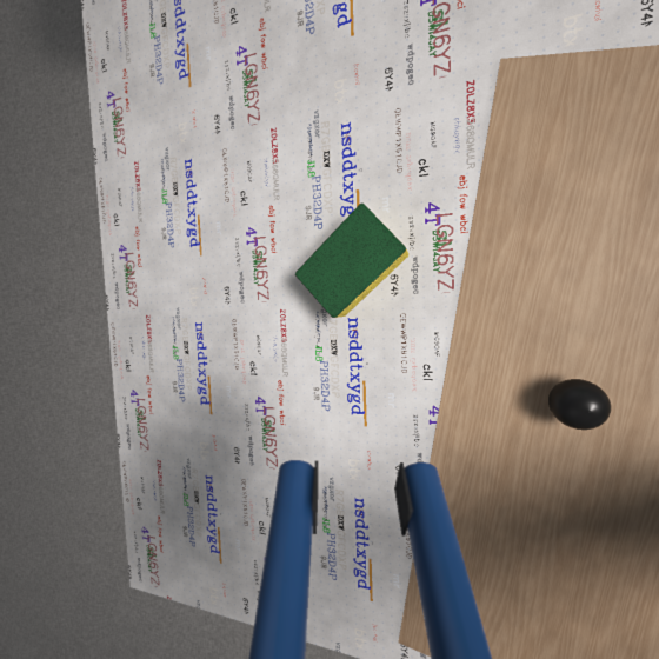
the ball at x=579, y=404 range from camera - 23.9 centimeters
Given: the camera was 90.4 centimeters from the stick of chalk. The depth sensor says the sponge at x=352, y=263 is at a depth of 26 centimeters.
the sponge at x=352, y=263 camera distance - 26 centimeters
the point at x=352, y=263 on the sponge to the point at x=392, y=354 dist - 9.2 centimeters
